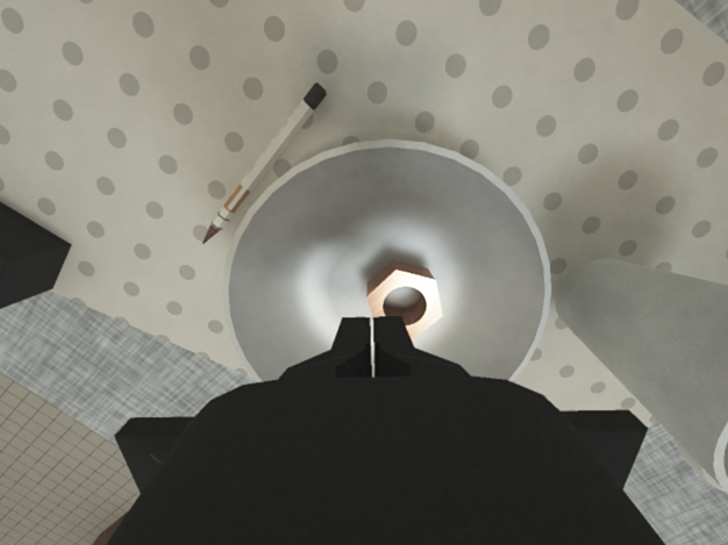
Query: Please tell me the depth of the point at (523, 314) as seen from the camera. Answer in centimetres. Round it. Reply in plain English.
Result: In camera coordinates, the point at (523, 314) has a depth of 16cm.
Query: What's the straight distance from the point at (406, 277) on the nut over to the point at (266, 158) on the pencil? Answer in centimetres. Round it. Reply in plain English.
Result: The vector from the point at (406, 277) on the nut to the point at (266, 158) on the pencil has a length of 10cm.
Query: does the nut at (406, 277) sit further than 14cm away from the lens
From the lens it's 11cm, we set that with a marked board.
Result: no
